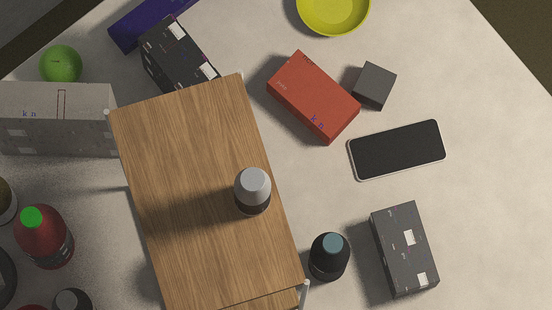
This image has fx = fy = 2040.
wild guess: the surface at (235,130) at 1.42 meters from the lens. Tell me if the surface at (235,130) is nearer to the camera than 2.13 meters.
nope
